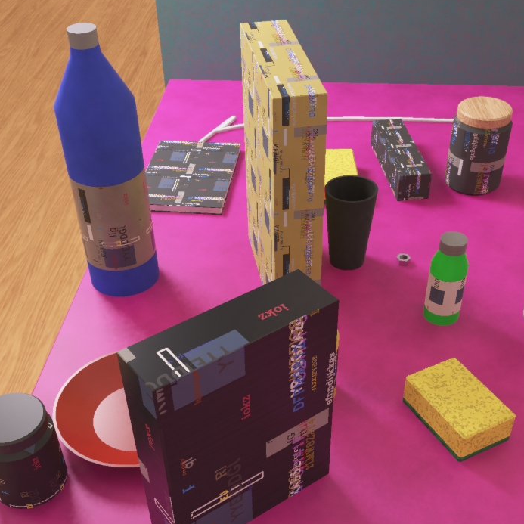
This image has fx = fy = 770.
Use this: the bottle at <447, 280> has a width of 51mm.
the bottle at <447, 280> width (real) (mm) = 51
